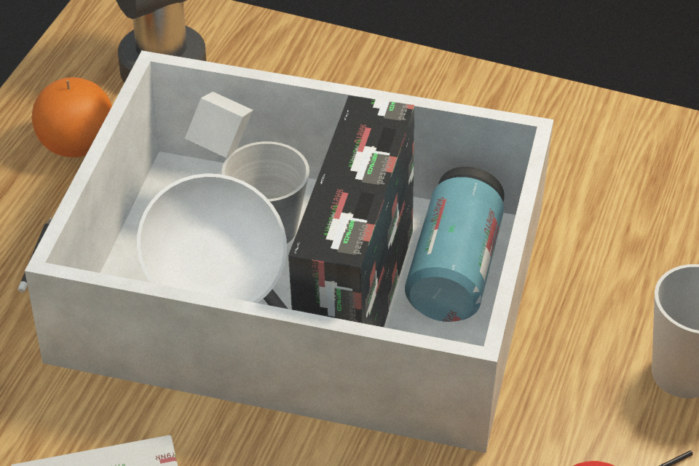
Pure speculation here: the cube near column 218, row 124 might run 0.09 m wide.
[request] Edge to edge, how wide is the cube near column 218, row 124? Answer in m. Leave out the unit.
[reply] 0.05
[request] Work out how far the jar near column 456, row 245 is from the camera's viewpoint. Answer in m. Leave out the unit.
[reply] 1.43
